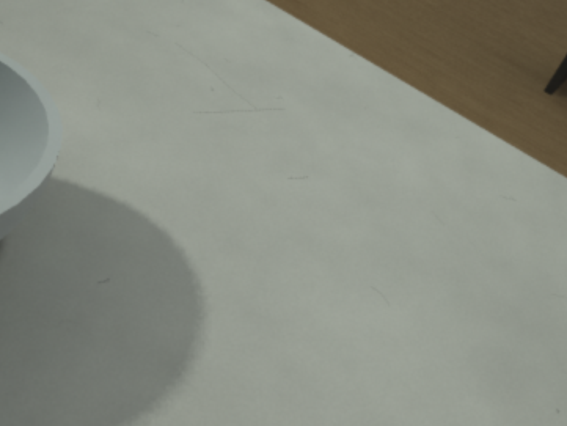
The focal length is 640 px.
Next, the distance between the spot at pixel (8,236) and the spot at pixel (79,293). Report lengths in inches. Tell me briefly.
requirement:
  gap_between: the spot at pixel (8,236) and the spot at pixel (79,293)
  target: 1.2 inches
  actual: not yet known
Roughly 1 inch in a straight line.
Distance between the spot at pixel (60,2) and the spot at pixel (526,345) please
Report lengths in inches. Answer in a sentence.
I get 8.3 inches.
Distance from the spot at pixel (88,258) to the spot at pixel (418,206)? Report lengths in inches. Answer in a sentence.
I'd say 4.5 inches.
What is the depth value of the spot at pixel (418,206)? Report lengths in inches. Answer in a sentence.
It's about 8.8 inches away.
